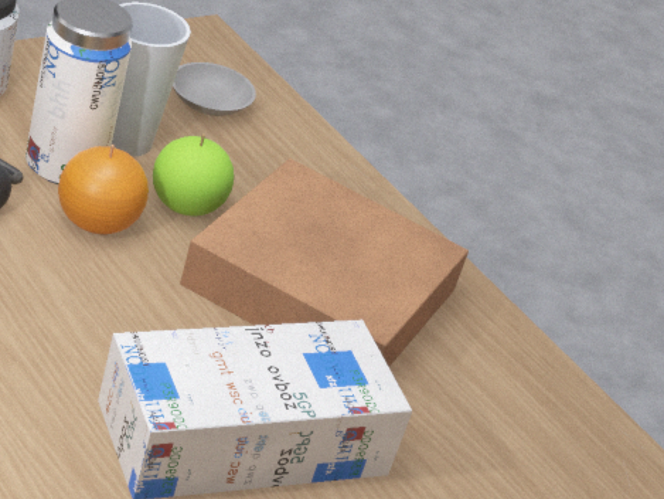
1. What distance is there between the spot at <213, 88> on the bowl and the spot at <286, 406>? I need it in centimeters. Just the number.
46.7
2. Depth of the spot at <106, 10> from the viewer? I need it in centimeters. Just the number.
119.5
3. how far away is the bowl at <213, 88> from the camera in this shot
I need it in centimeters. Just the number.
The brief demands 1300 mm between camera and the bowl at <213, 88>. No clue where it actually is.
140.9
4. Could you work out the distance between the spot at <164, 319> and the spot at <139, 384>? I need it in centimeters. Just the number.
15.6
